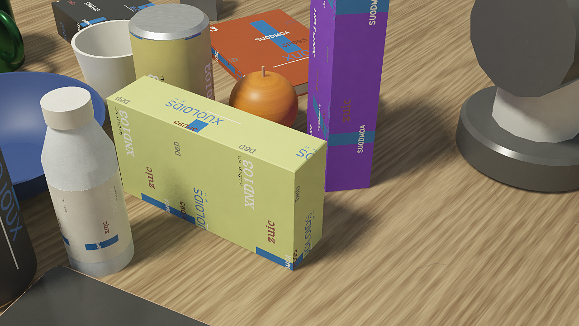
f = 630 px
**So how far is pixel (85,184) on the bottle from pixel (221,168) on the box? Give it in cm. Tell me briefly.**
Around 9.2 cm, point to point.

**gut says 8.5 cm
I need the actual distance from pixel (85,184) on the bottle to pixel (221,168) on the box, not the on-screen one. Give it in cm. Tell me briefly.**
It's about 9.2 cm.

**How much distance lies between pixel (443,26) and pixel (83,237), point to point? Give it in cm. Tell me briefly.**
54.3 cm or so.

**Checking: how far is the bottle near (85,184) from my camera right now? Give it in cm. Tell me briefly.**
It's 40.6 cm away.

